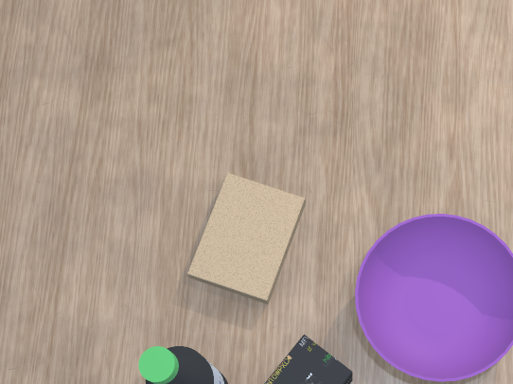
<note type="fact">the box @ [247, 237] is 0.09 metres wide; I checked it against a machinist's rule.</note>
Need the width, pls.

0.09 metres

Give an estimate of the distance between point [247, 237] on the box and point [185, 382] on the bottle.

roughly 0.23 metres

